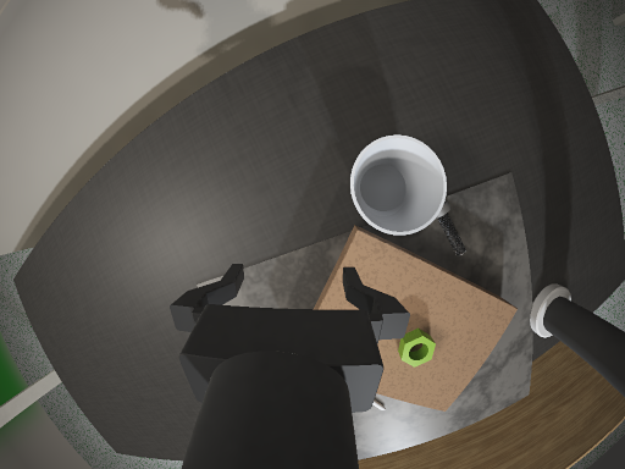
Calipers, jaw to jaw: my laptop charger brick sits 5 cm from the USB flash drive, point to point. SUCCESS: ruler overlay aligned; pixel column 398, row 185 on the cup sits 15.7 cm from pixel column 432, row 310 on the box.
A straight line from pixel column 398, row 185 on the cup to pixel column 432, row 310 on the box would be 15.7 cm long.
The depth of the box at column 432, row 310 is 28.8 cm.
